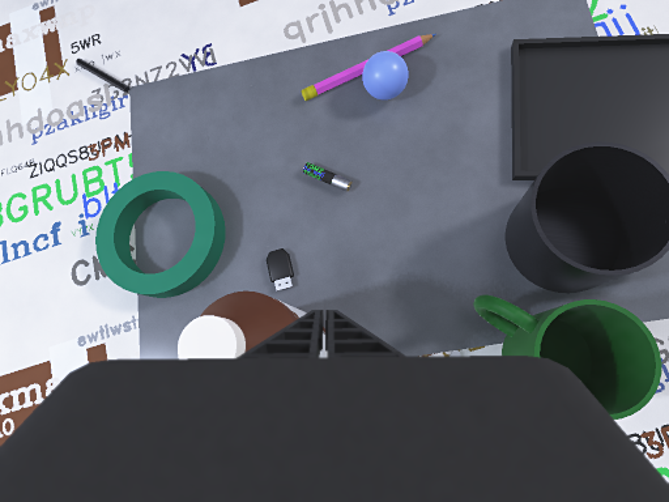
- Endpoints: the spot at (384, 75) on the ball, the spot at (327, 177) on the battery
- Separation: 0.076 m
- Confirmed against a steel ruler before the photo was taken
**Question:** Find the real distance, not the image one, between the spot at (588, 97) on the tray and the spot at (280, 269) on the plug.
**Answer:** 0.234 m

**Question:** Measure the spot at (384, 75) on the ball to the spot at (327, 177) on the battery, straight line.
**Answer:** 0.076 m

